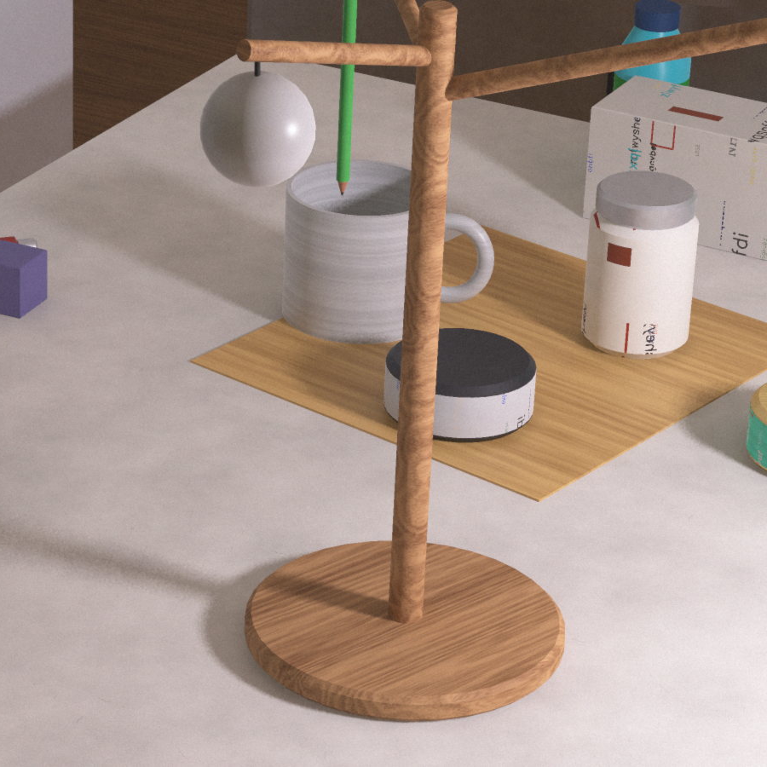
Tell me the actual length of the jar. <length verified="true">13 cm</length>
13 cm
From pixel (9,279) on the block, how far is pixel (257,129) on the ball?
roughly 66 cm
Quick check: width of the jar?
roughly 7 cm
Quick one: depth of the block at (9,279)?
roughly 222 cm
